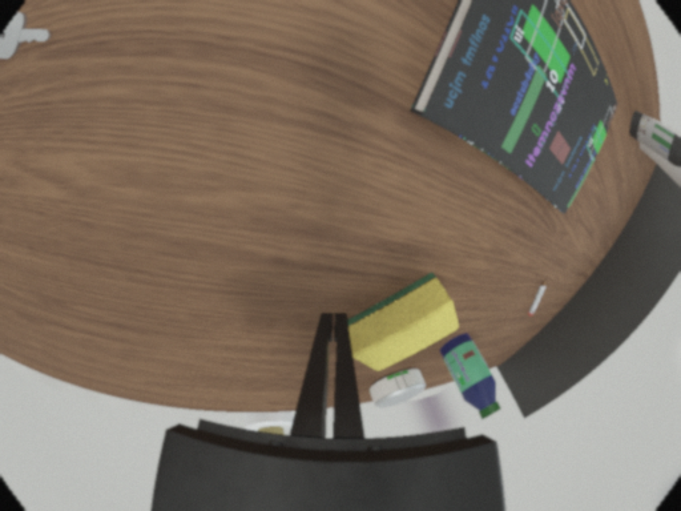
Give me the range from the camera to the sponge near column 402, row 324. ~7.2 inches.
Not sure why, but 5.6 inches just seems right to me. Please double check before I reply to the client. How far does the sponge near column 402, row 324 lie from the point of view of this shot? ~7.2 inches.
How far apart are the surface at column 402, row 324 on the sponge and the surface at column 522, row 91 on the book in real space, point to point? ~7 inches.
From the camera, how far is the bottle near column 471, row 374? ~10.7 inches.
